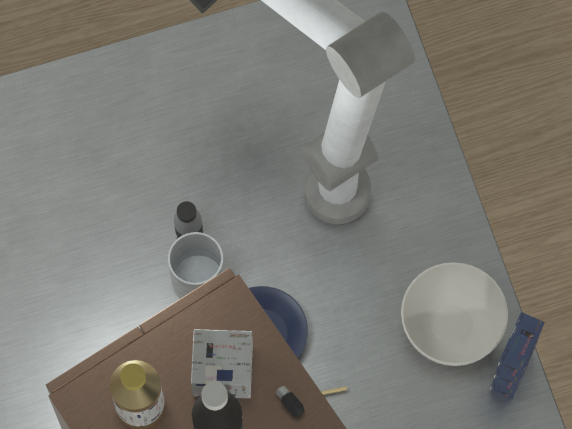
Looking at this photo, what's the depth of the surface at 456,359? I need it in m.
3.42
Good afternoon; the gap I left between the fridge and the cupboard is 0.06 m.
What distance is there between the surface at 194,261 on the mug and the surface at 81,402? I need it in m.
0.72
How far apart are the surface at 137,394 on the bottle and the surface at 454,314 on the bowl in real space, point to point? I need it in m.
0.9
